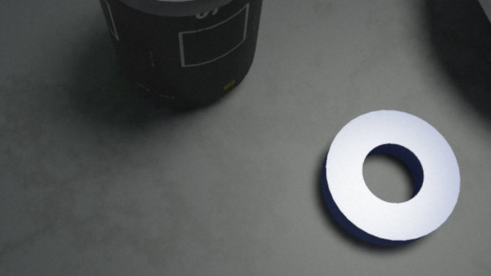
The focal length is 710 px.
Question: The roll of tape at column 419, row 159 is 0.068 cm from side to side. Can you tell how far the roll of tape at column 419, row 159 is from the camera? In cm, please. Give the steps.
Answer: 0.068 cm can't be right, so I'll go by the picture.
Physical span ≈ 6.8 cm
Endpoints: (341, 129), (437, 226)
Apparent span = √((437 − 341)² + (226 − 129)²) = 136 px
Distance = focal length × physical span / apparent span = 710 × 6.8 / 136 = 35.5 cm
